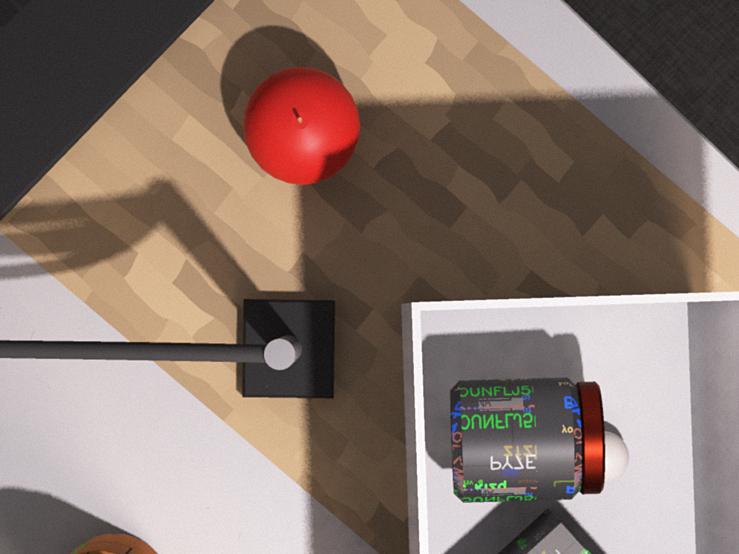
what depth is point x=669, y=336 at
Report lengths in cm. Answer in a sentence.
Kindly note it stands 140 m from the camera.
Roughly 135.1 cm. The 140 m figure must have the wrong number or unit.
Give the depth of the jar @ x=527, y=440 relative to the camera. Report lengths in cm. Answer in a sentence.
It's 124.5 cm away.
